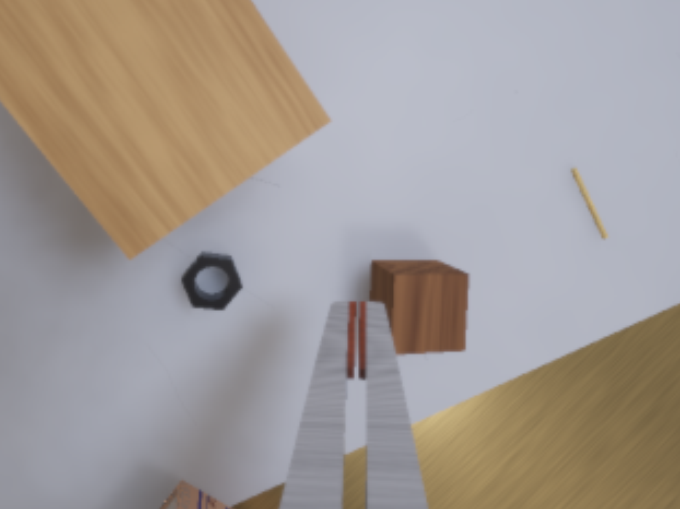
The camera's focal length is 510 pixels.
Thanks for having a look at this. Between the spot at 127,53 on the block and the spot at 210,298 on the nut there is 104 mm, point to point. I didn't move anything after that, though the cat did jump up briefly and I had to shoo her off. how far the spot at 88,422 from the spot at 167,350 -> 38 mm.
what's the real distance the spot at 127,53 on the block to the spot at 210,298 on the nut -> 104 mm.
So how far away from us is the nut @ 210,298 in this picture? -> 196 mm.
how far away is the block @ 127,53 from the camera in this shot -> 112 mm.
